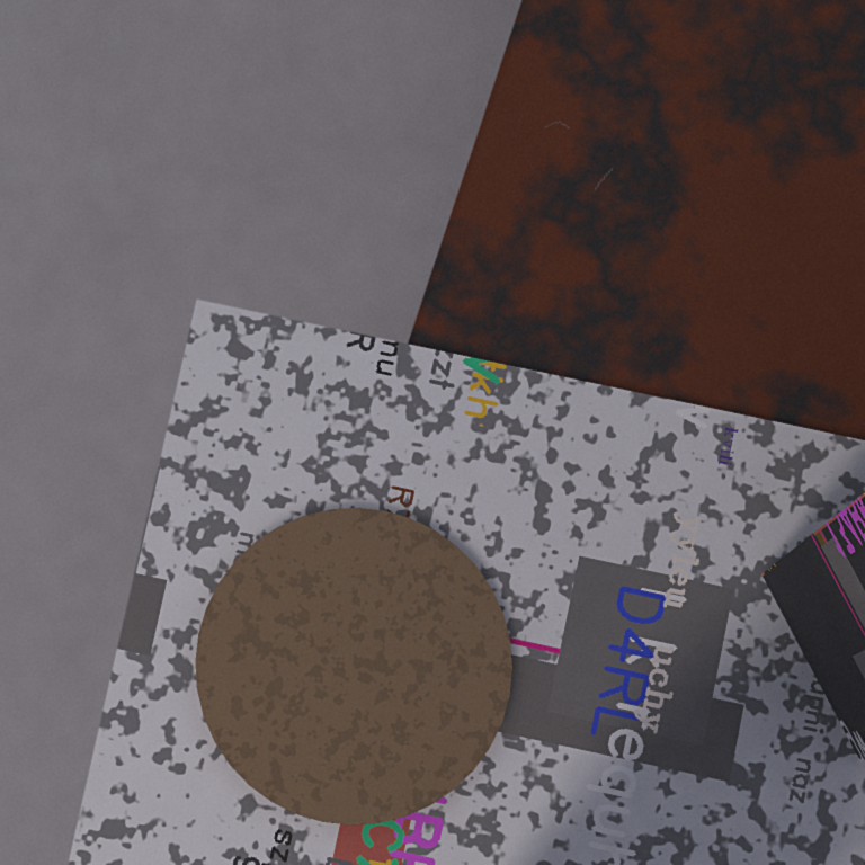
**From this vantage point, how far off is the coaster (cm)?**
82.2 cm or so.

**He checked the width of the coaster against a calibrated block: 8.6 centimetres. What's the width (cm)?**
It's 8.6 cm, as stated.

